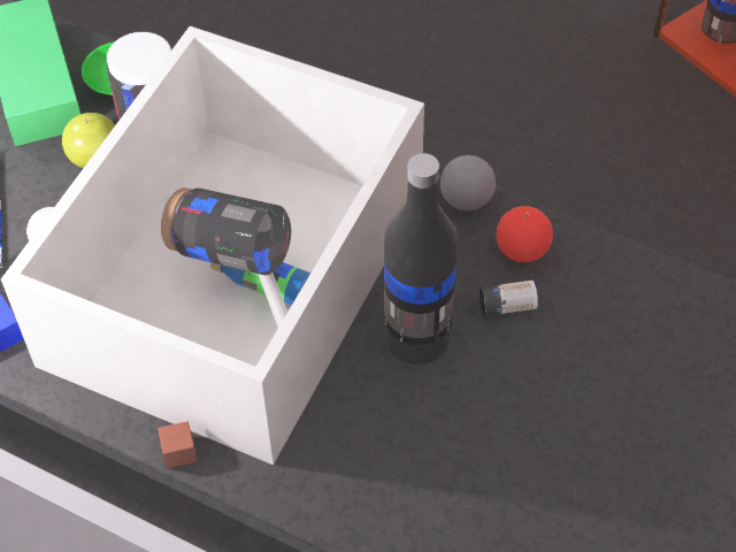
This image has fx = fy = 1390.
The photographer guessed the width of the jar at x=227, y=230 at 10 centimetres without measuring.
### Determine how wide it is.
Approximately 8 centimetres.

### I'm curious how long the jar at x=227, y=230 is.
close to 14 centimetres

